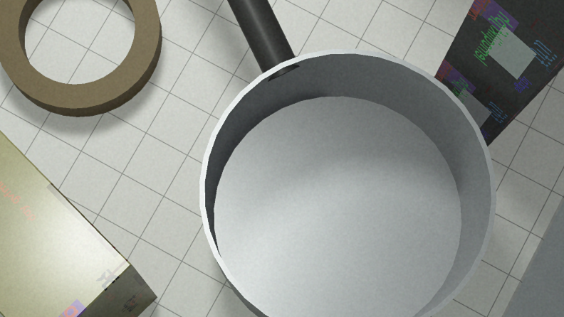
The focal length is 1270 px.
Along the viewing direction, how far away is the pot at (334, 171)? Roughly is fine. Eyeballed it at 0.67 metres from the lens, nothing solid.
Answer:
0.83 metres.
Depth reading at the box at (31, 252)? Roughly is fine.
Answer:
0.64 metres.
